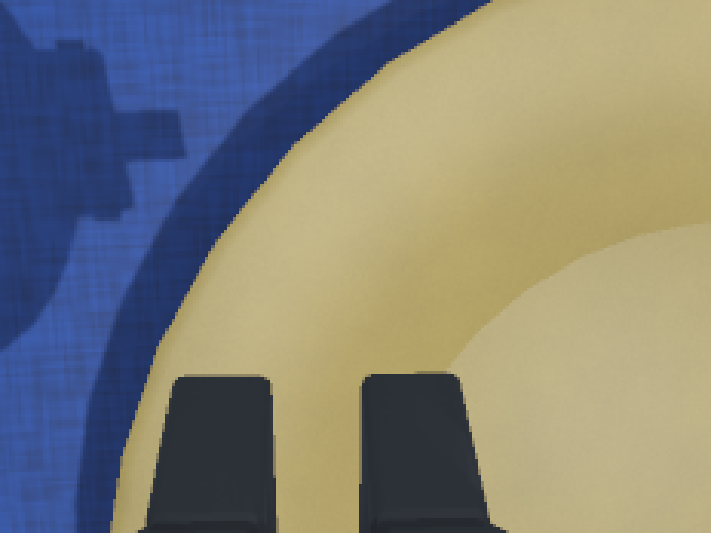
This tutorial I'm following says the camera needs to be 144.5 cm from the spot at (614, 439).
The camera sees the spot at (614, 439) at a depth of 22.3 cm.
